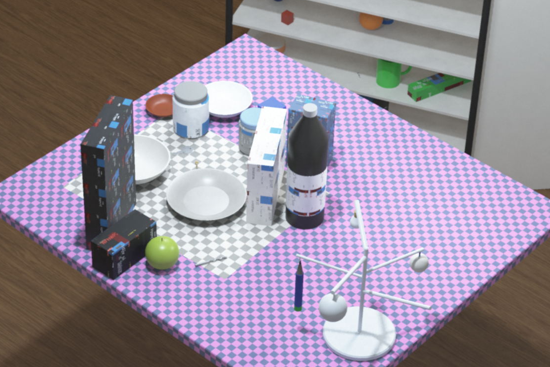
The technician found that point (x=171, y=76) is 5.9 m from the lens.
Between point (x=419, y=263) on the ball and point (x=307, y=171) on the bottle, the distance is 0.4 m.
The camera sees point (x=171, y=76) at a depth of 5.9 m.
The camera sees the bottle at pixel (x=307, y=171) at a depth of 3.9 m.
